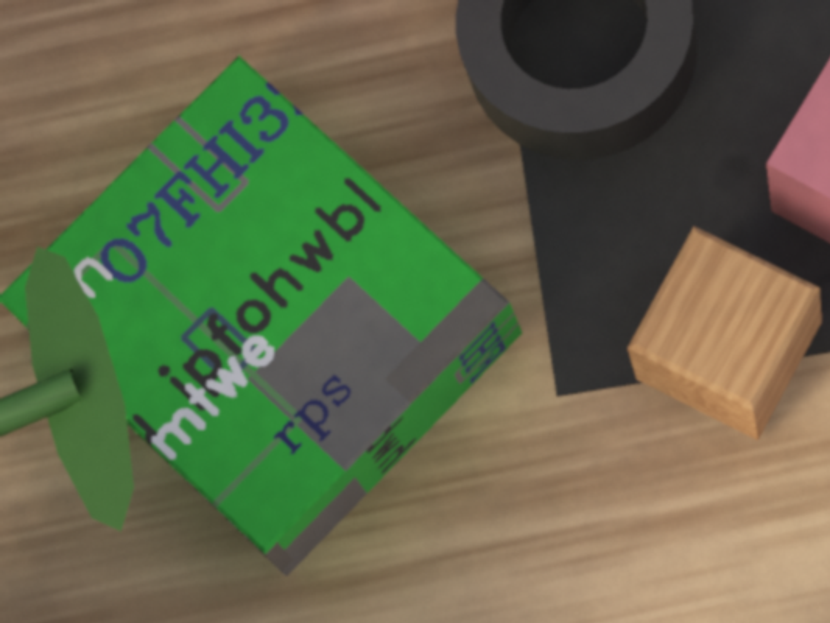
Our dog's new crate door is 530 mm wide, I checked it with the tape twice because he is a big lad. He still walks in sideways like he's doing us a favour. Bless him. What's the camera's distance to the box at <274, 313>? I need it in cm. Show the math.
Real size ≈ 8.5 cm
Endpoints: (122, 173), (407, 449)
Apparent size = sqrt((407 - 122)^2 + (449 - 173)^2) = 397 px
Focal length ≈ 3250 px
Distance from the camera = focal length * real size / apparent size = 3250 * 8.5 / 397 = 69.6 cm
